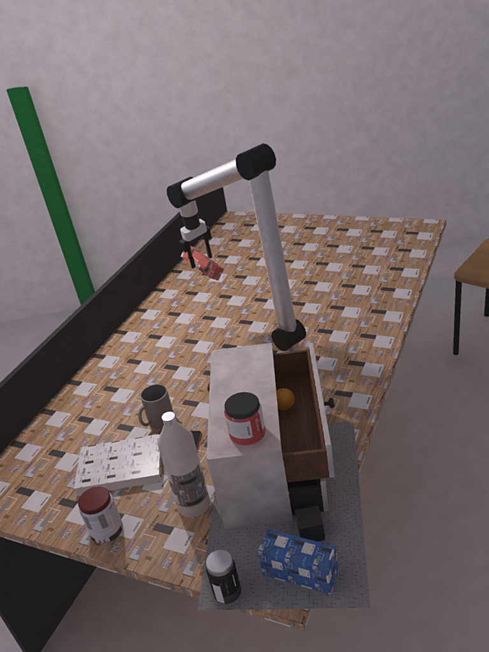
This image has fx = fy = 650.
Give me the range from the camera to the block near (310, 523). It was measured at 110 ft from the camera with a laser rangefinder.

It looks closer to 5 ft, so I'd double-check that 110 ft.

